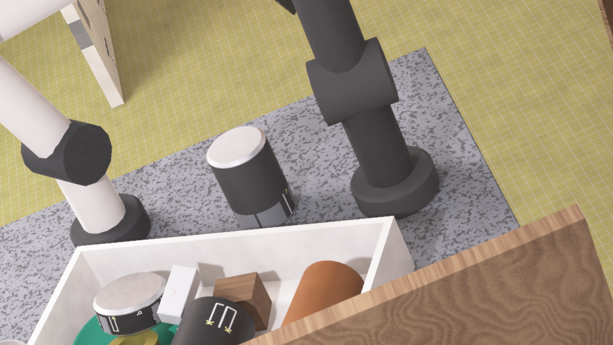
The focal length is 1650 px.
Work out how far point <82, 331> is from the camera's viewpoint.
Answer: Approximately 1.87m.
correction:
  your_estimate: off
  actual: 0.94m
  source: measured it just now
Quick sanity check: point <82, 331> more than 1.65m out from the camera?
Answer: Nope.
